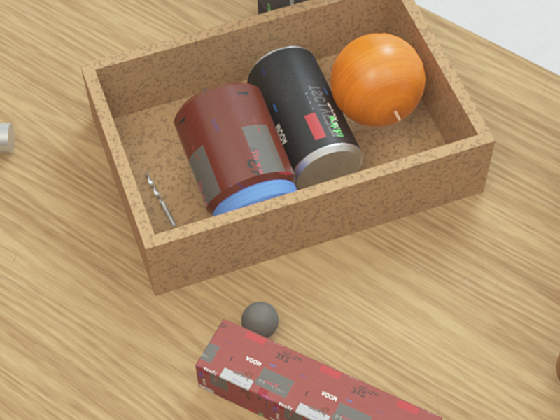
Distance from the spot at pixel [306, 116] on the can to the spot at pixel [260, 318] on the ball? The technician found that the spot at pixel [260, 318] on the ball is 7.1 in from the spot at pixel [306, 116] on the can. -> Straight line: 7.1 in.
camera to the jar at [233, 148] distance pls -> Depth: 38.1 in.
